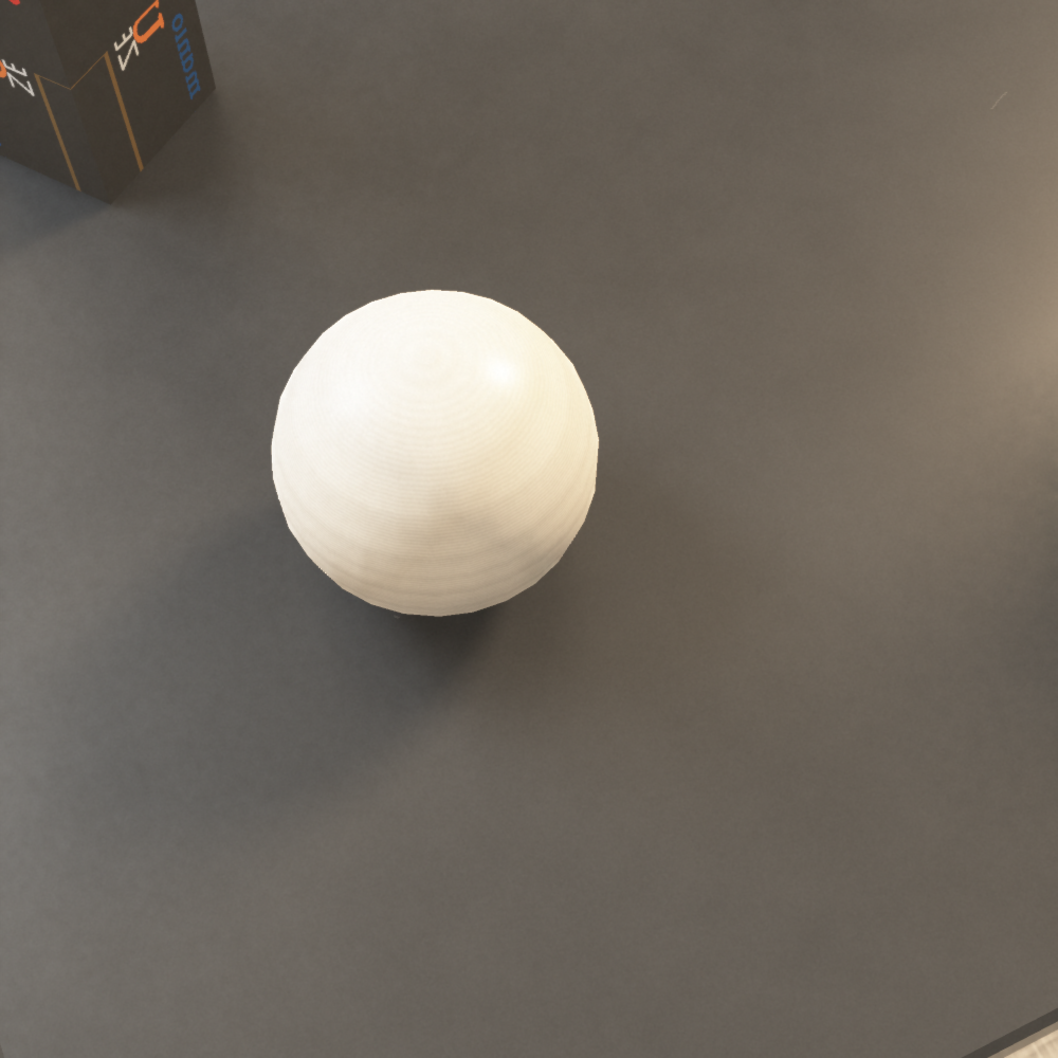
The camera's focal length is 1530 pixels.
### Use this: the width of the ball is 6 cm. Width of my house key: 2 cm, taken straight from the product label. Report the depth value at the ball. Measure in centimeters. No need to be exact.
Roughly 26 cm.

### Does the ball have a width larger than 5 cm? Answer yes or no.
Yes.

